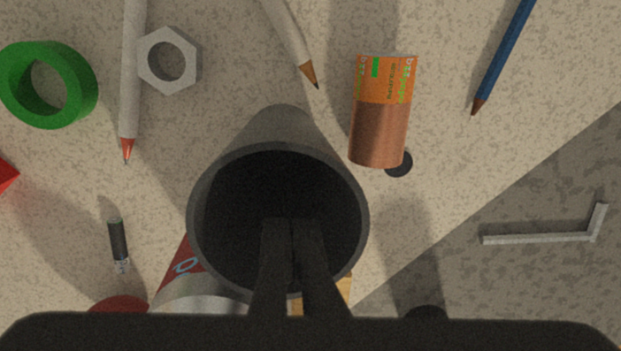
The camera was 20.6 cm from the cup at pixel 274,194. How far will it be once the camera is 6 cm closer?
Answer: 14.6 cm.
